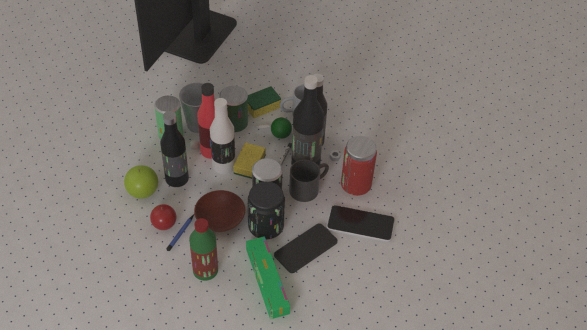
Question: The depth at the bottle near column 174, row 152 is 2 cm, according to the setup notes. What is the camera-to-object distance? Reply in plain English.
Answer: About 2 meters, going by the photo. Is 2 cm a typo?

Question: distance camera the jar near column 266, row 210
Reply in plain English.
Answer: I'd estimate 1.91 meters.

